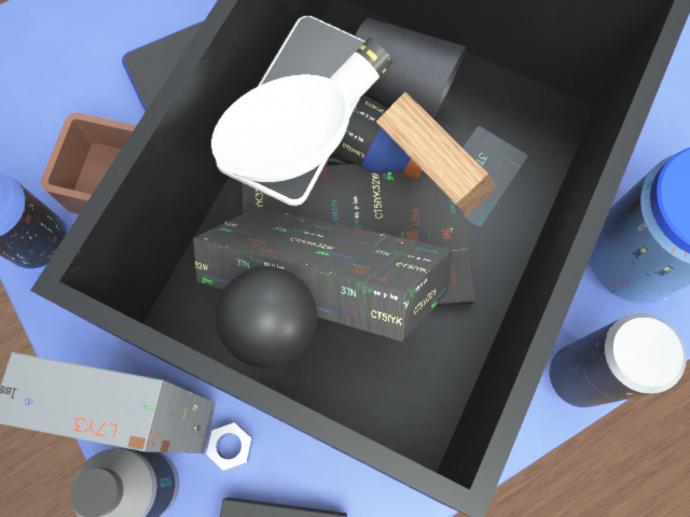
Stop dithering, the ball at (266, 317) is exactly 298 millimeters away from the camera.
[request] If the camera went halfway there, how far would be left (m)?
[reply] 0.149 metres.
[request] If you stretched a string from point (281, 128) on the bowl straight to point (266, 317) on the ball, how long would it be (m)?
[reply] 0.117 metres.
